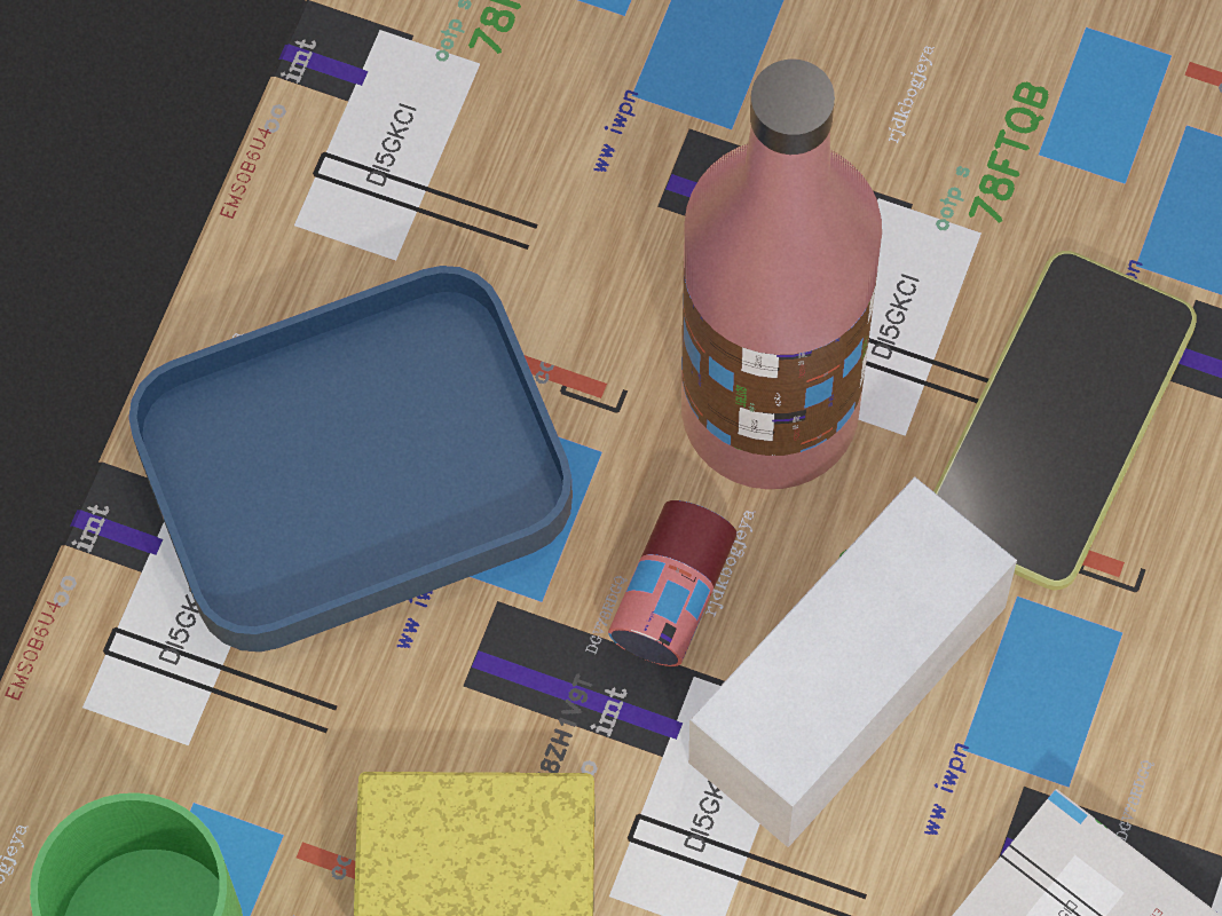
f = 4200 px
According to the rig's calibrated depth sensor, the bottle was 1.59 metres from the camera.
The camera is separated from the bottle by 1.59 metres.
